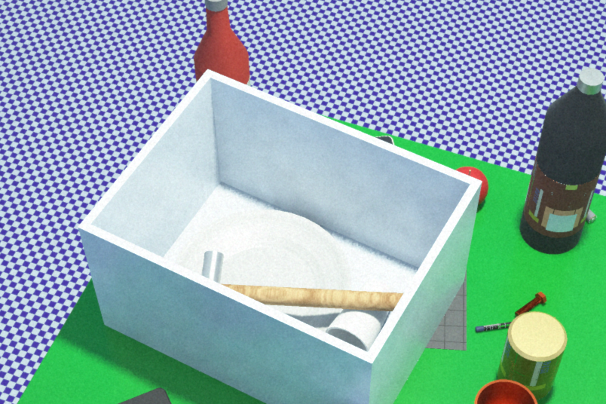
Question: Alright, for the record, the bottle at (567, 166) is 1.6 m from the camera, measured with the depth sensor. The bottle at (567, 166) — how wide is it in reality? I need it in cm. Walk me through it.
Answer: Distance: about 160.0 cm (as stated)
Edges: (536, 150), (600, 170)
Span in pixels = sqrt((600 - 536)^2 + (170 - 150)^2) = 67 px
Focal length: about 1200 px
Physical span = distance * span in pixels / focal length = 160.0 * 67 / 1200 = 8.9 cm
